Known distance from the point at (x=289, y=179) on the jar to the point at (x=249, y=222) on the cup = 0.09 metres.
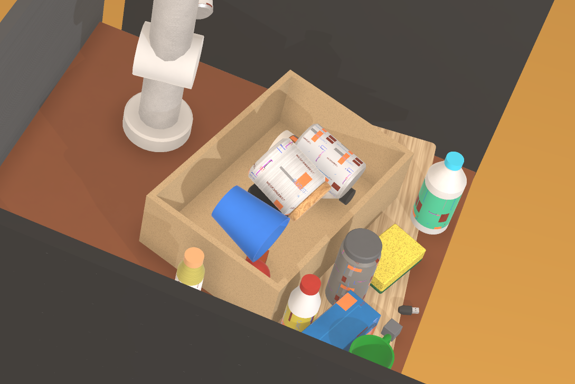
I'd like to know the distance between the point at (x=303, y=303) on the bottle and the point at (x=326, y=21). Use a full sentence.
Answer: Between the point at (x=303, y=303) on the bottle and the point at (x=326, y=21), the distance is 0.67 metres.
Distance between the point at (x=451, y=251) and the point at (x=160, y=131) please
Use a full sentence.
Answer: The point at (x=451, y=251) and the point at (x=160, y=131) are 1.29 metres apart.
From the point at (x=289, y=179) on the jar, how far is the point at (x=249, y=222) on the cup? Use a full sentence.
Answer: The direct distance between the point at (x=289, y=179) on the jar and the point at (x=249, y=222) on the cup works out to 0.09 metres.
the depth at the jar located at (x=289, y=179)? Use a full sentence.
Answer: The range from the camera to the jar located at (x=289, y=179) is 2.08 metres.
